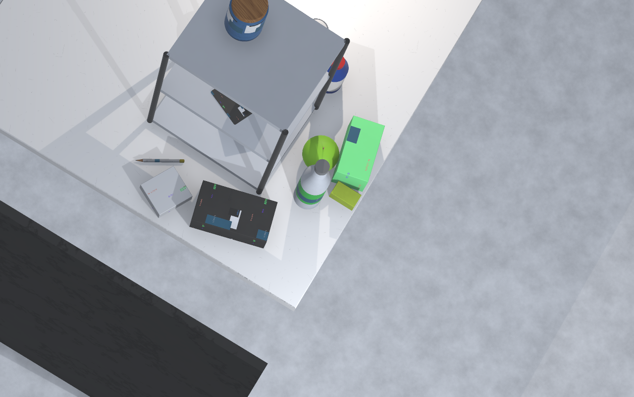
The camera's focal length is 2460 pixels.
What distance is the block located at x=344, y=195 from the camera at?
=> The depth is 17.1 feet.
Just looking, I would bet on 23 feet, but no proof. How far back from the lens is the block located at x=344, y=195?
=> The camera is 17.1 feet from the block located at x=344, y=195.
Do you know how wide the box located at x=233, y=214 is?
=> Something like 0.3 feet.
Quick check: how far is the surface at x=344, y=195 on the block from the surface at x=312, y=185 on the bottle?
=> Somewhere around 0.5 feet.
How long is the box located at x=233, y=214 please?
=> 0.5 feet or so.
